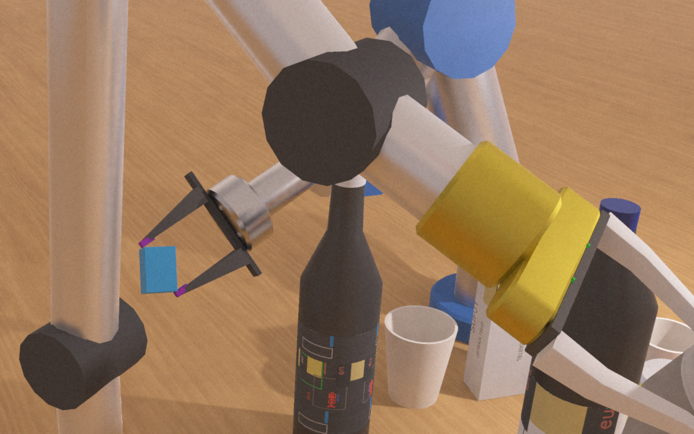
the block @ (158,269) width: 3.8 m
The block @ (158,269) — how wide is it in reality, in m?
3.8 m can't be right. It looks like about 0.036 m.
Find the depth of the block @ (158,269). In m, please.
0.818 m.
